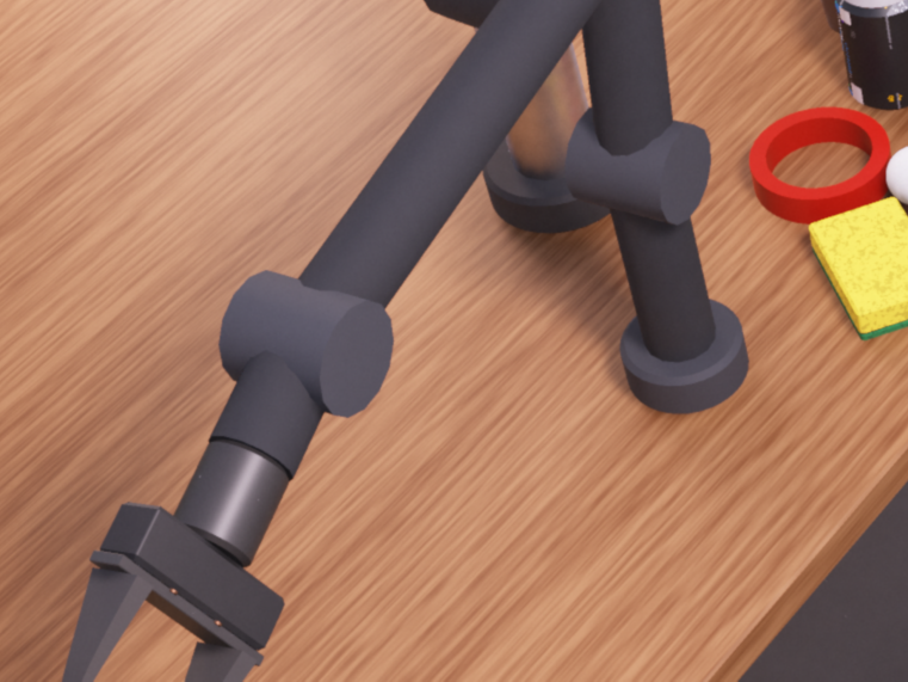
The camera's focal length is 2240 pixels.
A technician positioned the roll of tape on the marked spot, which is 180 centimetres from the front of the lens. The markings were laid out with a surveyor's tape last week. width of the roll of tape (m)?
0.11

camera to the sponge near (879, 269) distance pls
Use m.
1.64

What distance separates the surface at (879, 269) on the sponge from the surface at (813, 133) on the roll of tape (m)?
0.19

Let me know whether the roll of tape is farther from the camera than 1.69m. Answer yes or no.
Yes.

